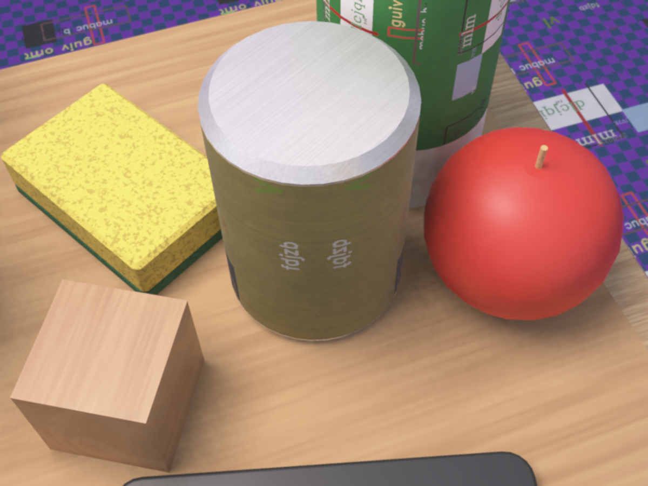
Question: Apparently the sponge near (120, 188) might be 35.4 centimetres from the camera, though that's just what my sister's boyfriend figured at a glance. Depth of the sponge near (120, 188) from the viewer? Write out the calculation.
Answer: Actual span ≈ 9.6 cm
Endpoints: (49, 120), (204, 253)
Span in pixels = √((204 - 49)² + (253 - 120)²) = 204 px
Focal length ≈ 830 px
Depth = focal length · actual span / span in pixels = 830 · 9.6 / 204 = 39.1 cm
